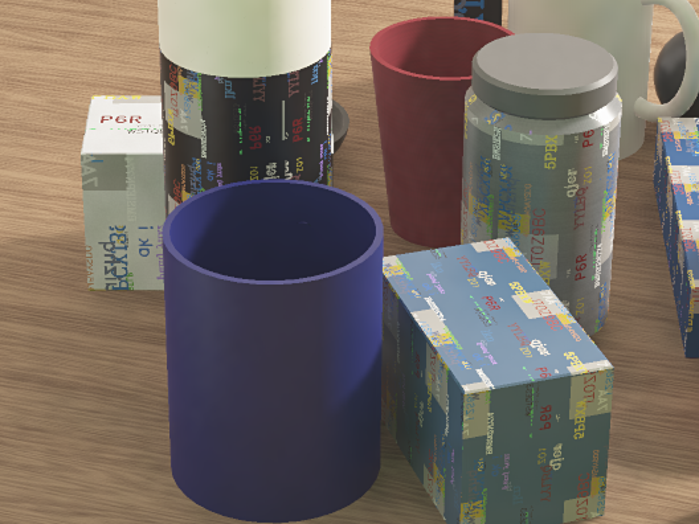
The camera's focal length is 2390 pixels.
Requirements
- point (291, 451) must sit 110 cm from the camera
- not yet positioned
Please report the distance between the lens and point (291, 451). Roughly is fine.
approx. 98 cm

